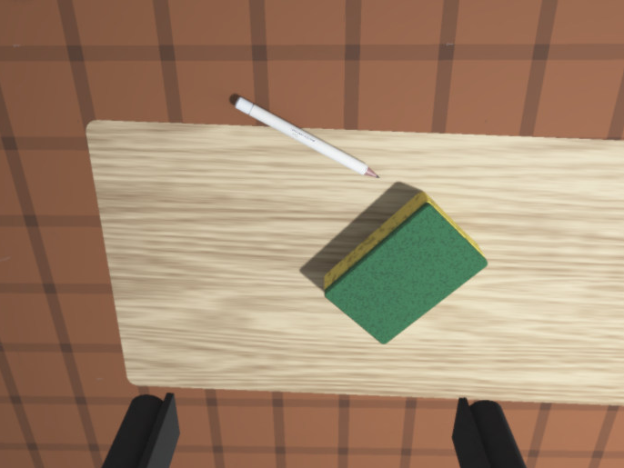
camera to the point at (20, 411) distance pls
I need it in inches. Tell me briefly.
16.7 inches.
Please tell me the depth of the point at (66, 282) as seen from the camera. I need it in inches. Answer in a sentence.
It's about 14.5 inches away.
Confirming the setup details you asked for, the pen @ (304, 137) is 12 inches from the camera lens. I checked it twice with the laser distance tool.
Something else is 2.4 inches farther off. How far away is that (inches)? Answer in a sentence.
That would be 14.4 inches.
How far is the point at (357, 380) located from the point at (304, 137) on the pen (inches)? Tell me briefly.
Straight line: 7.7 inches.
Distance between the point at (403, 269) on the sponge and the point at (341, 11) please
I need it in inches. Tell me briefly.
Straight line: 6.1 inches.
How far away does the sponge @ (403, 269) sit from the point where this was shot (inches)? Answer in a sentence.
The camera is 12.6 inches from the sponge @ (403, 269).
